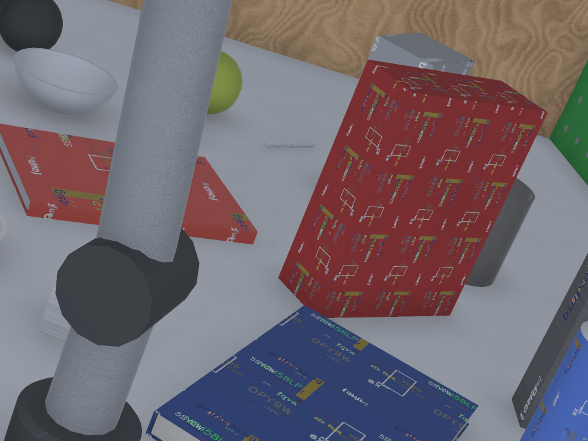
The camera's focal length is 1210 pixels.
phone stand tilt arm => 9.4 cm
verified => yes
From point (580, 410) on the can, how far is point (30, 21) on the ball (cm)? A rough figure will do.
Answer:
My estimate is 70 cm.
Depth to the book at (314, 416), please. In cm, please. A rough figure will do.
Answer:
Roughly 80 cm from the viewpoint.
